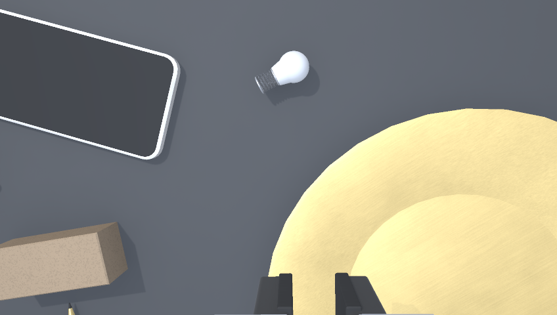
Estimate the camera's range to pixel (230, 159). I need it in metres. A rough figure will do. 0.23 m
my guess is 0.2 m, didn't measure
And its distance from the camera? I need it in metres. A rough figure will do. 0.23 m
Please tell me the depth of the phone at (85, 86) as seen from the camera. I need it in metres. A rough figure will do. 0.22 m
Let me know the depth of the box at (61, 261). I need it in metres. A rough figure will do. 0.22 m
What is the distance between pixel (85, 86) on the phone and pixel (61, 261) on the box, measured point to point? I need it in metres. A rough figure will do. 0.11 m
